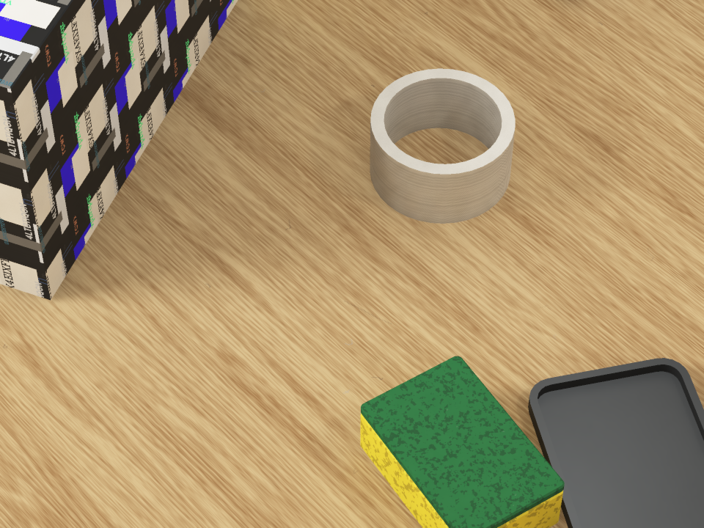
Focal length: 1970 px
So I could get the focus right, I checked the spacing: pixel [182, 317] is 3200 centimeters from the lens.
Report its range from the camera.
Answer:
It looks closer to 122.5 centimeters, so I'd double-check that 3200 centimeters.
